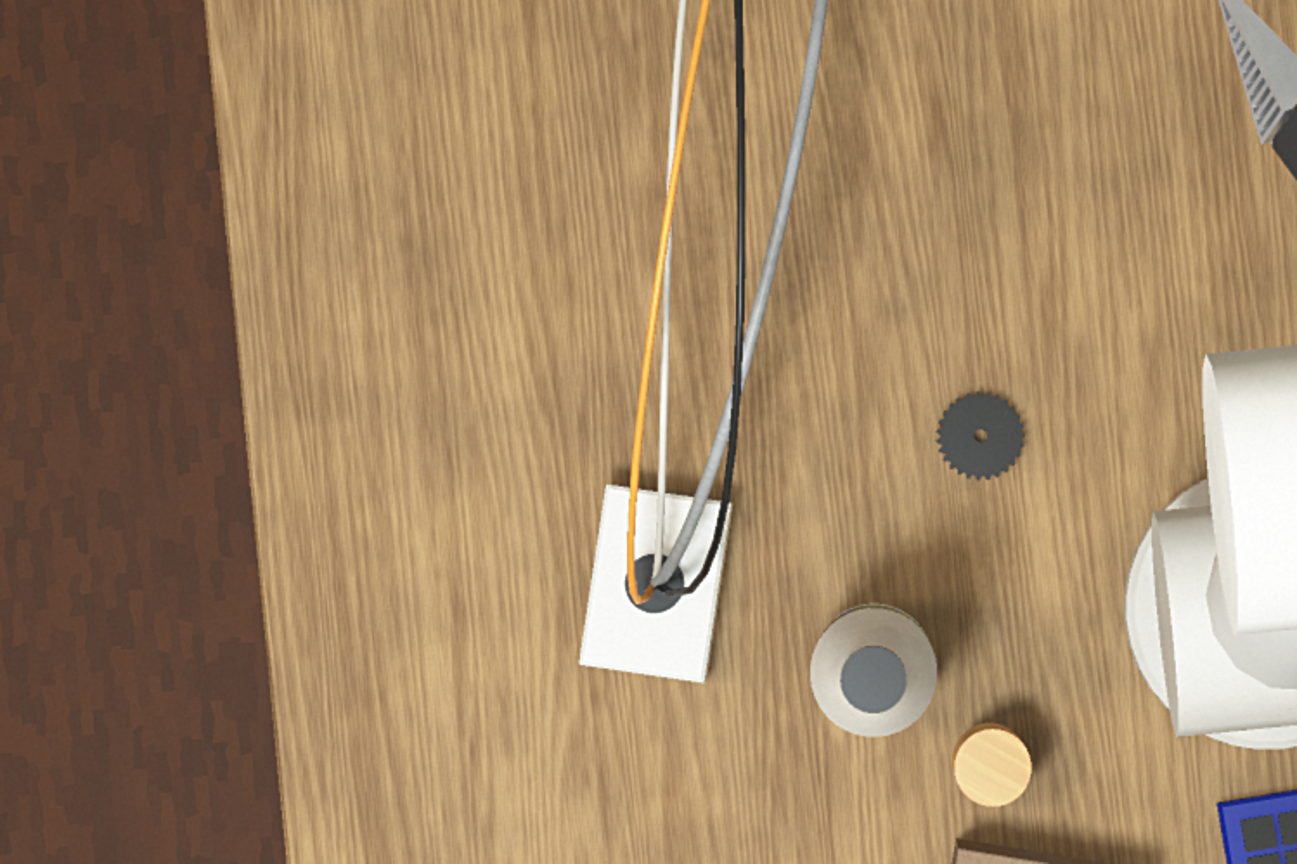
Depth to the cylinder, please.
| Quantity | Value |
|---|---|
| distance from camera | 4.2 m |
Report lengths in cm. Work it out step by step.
Distance = 420.0 cm (from the question)
There's nothing to calculate: the depth is 420.0 cm.
